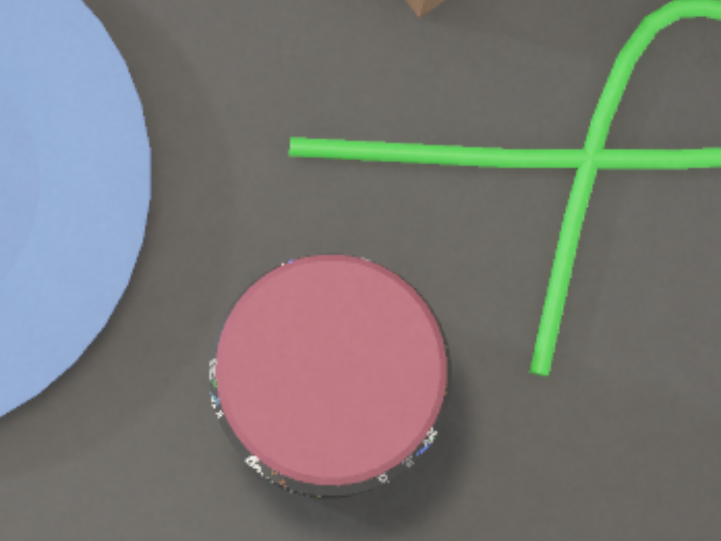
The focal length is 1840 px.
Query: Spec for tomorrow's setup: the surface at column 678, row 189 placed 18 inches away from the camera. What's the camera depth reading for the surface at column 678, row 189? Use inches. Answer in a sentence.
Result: The camera is 24.7 inches from the surface at column 678, row 189.
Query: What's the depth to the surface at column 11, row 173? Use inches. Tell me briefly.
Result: Estimated at 24.4 inches.
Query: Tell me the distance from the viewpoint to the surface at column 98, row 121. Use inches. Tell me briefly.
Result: 24.1 inches from the camera.
